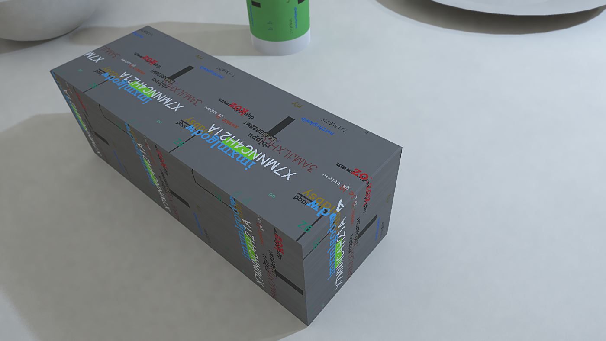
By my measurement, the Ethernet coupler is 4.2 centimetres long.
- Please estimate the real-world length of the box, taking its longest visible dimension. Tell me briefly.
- The span of the box along its longest direction is 21.7 centimetres.
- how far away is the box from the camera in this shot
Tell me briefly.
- The box has a depth from the camera of 19.5 centimetres.
